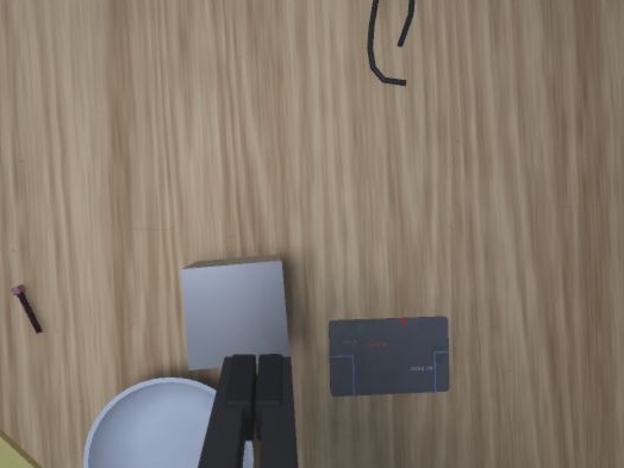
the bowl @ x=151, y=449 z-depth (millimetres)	284
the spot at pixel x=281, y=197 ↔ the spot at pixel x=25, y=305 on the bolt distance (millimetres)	187
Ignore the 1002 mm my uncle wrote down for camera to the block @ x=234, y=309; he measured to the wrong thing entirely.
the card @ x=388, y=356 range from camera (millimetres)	305
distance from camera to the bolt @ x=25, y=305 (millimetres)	271
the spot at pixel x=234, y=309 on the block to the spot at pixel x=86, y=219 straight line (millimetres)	130
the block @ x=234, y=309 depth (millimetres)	237
